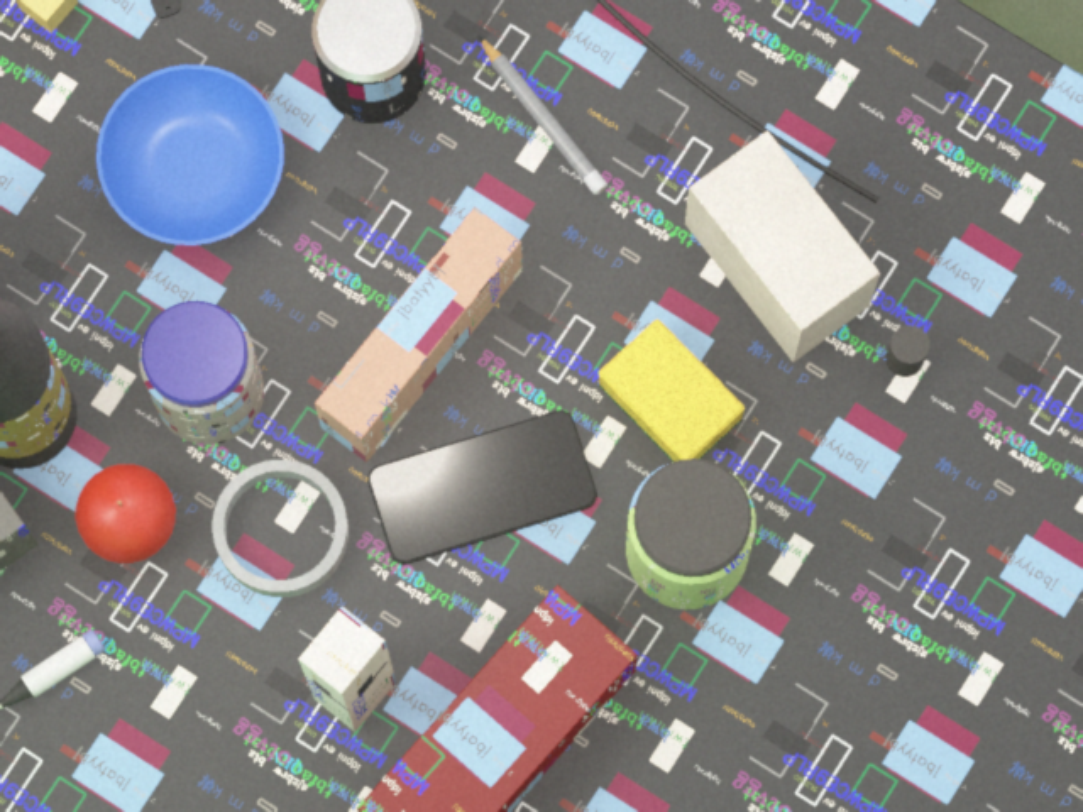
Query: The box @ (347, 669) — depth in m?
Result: 2.62 m
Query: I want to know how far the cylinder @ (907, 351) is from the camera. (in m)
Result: 2.81 m
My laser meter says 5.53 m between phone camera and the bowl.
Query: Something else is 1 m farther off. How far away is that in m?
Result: 6.53 m
